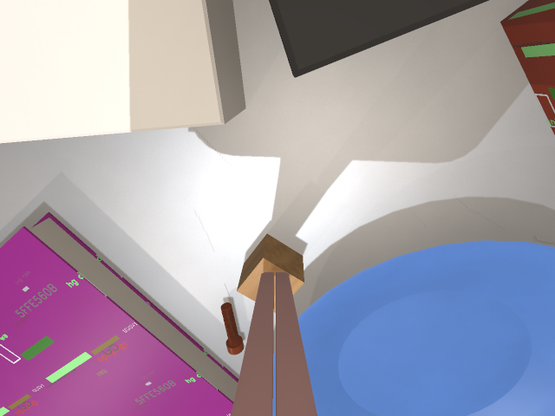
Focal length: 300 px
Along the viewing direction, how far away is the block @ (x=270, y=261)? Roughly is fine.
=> I'd say 13cm.
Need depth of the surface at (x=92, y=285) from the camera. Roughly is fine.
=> About 14cm from the camera.
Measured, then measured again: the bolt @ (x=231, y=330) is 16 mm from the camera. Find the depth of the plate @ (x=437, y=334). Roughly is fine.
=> It's about 16cm away.
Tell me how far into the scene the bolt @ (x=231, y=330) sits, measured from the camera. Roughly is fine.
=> About 16cm, going by the photo. Is 16 mm a typo?
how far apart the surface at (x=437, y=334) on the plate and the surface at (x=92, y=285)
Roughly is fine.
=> 18cm or so.
